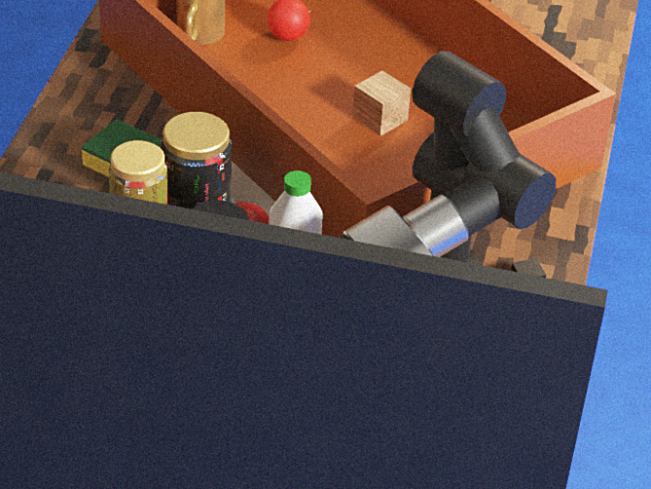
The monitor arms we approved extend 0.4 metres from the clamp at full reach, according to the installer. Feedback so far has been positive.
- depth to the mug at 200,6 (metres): 2.4
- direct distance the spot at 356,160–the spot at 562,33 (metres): 0.4
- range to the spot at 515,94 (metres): 2.4
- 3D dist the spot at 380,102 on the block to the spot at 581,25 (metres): 0.4
